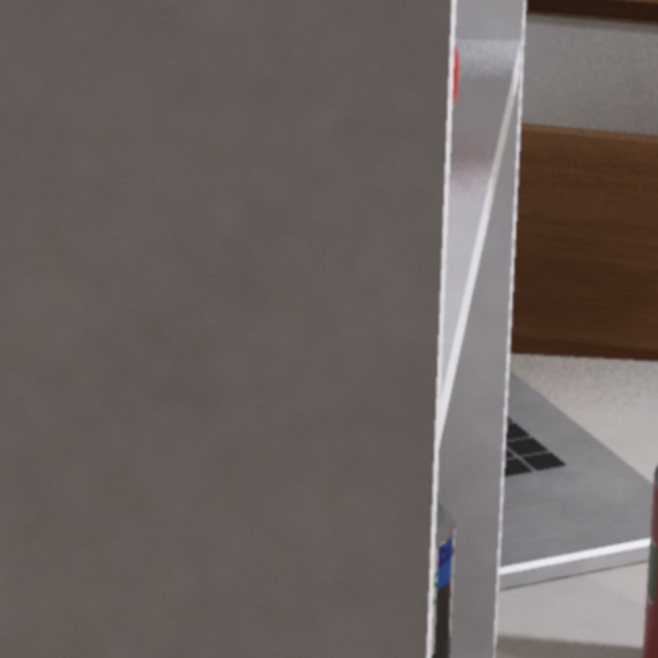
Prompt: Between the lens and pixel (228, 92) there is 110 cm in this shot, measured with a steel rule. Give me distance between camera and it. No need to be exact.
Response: 110 cm

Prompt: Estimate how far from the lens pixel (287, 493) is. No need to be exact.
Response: about 115 cm

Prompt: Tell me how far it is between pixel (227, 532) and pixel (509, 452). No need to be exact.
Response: about 65 cm

